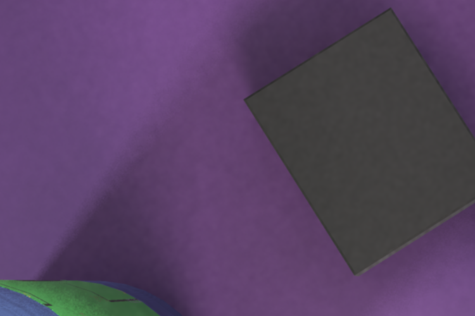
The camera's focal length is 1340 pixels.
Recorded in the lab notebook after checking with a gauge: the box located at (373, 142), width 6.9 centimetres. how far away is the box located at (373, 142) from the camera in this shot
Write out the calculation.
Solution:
True size ~ 6.9 cm (as stated)
Edge pixels: (299, 188), (447, 95)
Size in the image = sqrt((447 - 299)**2 + (188 - 95)**2) = 175 px
Depth = focal length * true size / size in the image = 1340 * 6.9 / 175 = 52.8 cm
